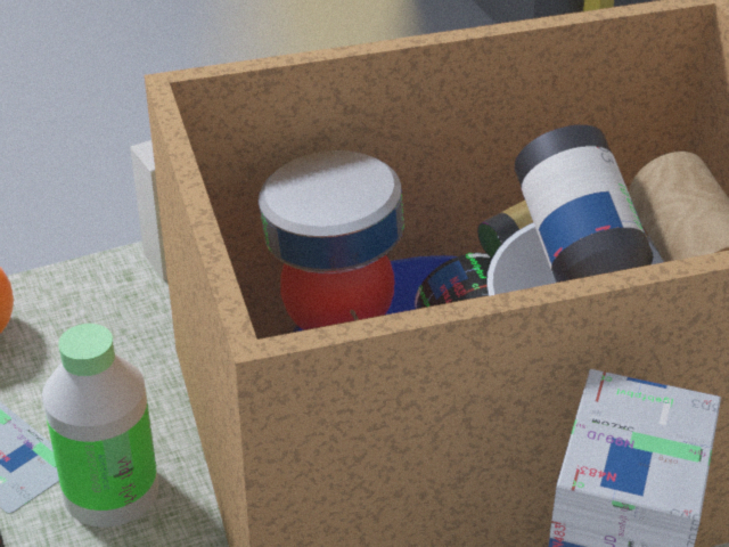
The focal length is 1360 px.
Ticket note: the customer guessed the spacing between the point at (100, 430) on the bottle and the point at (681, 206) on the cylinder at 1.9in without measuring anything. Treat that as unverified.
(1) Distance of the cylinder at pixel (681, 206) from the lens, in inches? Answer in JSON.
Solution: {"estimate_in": 29.3}
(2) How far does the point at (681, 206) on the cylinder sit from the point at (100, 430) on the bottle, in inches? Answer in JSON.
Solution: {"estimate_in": 13.7}
